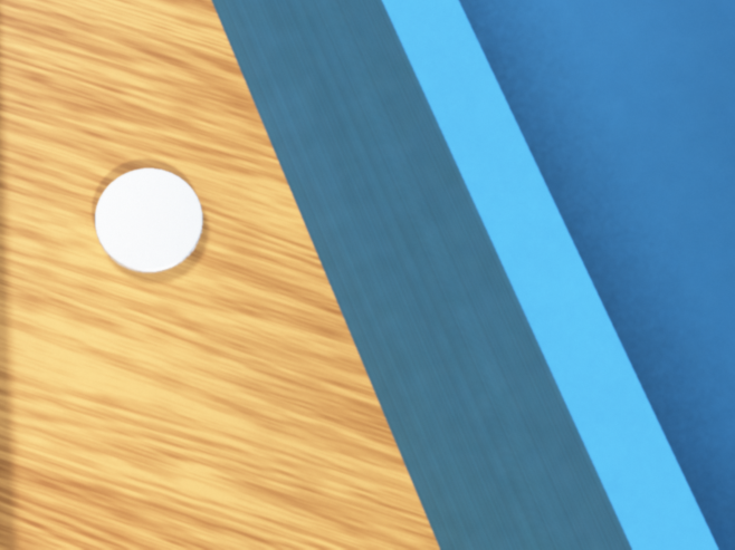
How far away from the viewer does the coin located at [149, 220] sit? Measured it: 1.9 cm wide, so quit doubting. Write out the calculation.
Physical span ≈ 1.9 cm (as stated)
Opposite edges: (95, 220), (201, 220)
Span in pixels = 201 − 95 = 106 px
Focal length ≈ 1570 px
Depth = focal length × physical span / span in pixels = 1570 × 1.9 / 106 = 28.1 cm
